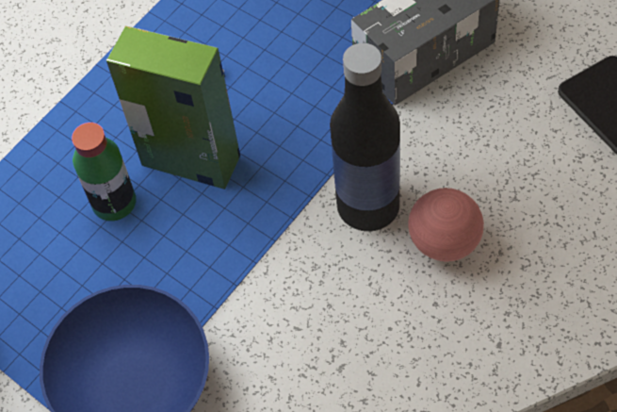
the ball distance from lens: 40.3 inches
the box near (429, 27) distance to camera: 44.4 inches
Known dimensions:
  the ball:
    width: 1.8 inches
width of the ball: 1.8 inches
